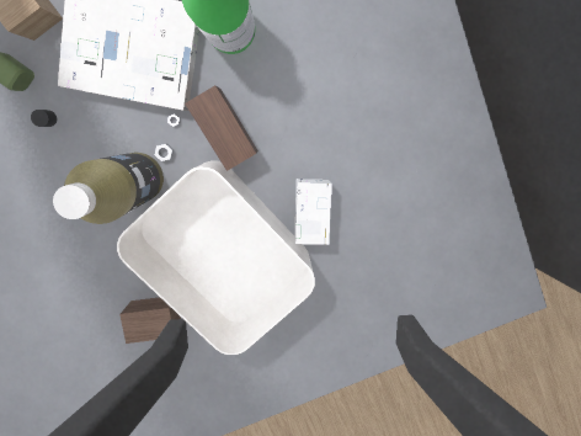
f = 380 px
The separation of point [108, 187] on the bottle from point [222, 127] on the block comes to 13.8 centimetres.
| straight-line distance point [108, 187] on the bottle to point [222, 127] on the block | 13.8 centimetres |
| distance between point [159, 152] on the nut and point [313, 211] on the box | 20.5 centimetres |
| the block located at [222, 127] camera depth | 42.7 centimetres |
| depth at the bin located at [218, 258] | 50.8 centimetres |
